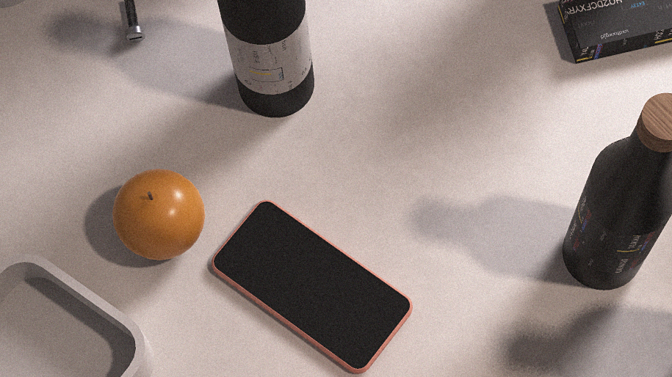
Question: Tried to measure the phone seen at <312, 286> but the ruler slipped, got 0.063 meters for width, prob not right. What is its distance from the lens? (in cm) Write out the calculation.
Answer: Actual span ≈ 7.0 cm
Edge pixels: (284, 323), (339, 247)
Apparent span = √((339 - 284)² + (323 - 247)²) = 94 px
Focal length ≈ 1260 px
Distance = focal length × actual span / apparent span = 1260 × 7.0 / 94 = 93.8 cm
